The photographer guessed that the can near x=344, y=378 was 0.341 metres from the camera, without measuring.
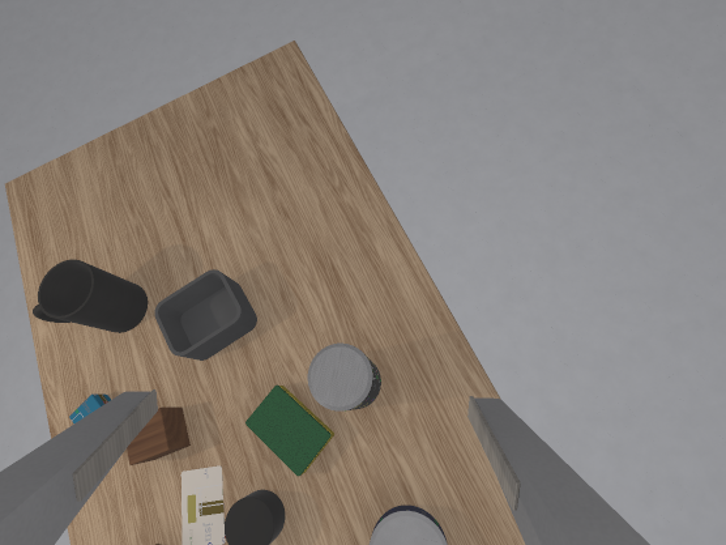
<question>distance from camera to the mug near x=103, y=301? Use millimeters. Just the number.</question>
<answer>502</answer>
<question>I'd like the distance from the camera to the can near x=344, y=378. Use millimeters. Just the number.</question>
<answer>402</answer>
